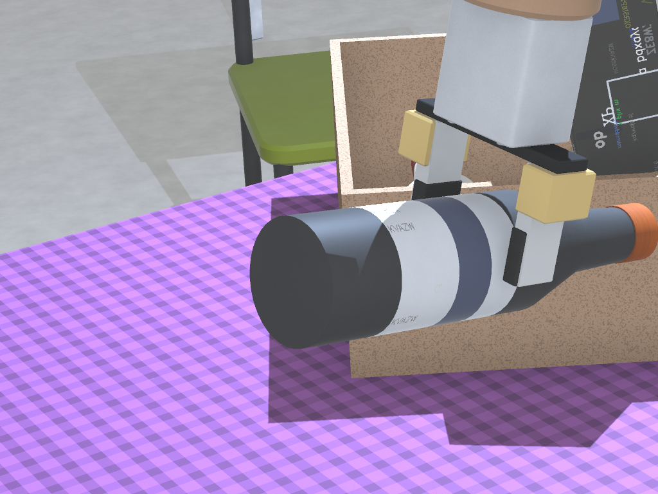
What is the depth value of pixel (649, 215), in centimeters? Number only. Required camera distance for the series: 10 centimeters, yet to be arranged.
97.6
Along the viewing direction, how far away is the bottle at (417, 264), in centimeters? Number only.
85.1
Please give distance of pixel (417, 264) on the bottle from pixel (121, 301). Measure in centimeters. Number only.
45
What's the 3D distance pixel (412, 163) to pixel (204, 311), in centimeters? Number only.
21.6
